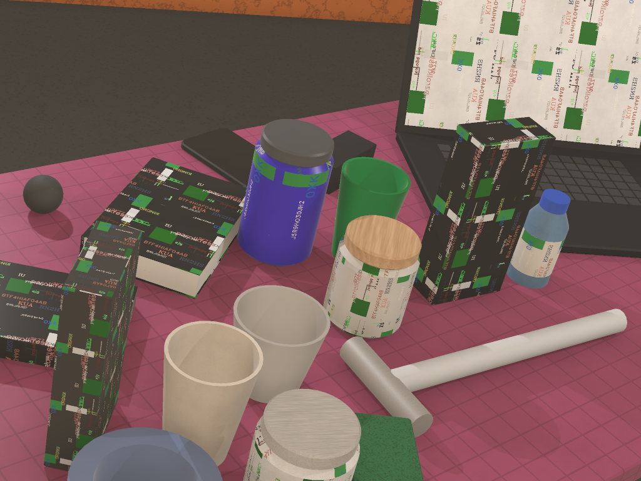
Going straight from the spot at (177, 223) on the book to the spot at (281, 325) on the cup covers 186 mm.
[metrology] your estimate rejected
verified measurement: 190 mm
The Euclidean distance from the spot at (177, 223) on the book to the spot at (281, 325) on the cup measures 190 mm.
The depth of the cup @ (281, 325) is 1028 mm.
